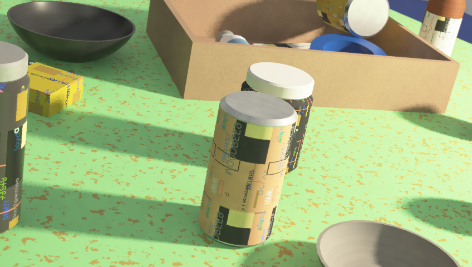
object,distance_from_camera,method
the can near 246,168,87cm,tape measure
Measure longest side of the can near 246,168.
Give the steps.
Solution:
Distance ≈ 87.0 cm (your figure)
Endpoints: (231, 245), (262, 93)
Apparent size = √((262 − 231)² + (245 − 93)²) = 155 px
Focal length ≈ 750 px
True size = distance × apparent size / focal length = 87.0 × 155 / 750 = 18.0 cm
